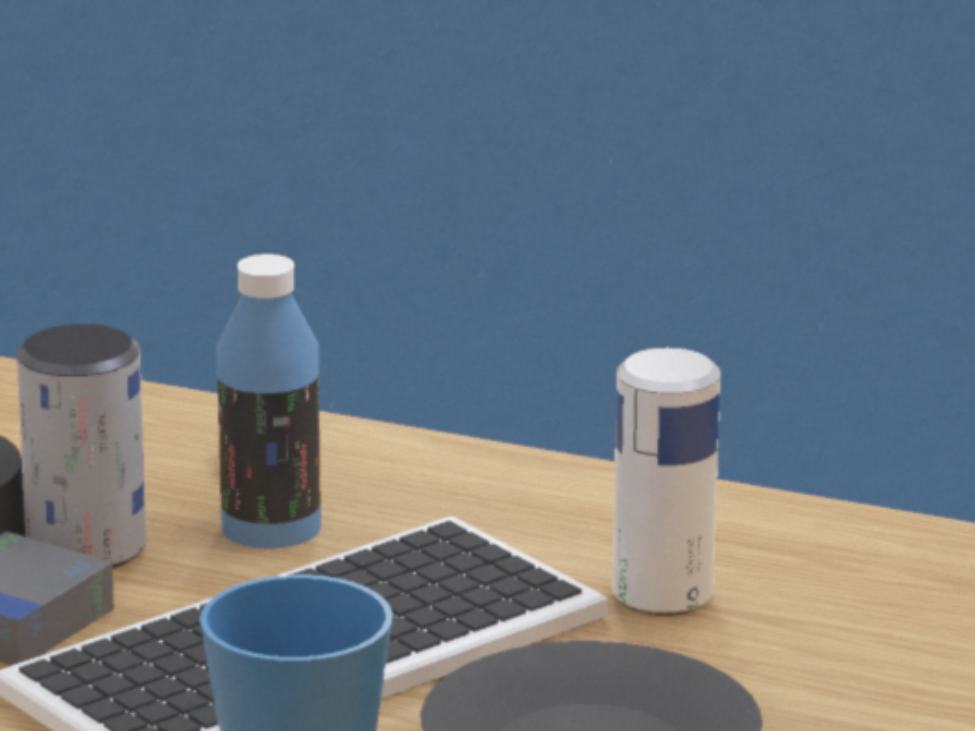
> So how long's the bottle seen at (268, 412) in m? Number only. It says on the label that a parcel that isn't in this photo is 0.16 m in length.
0.16
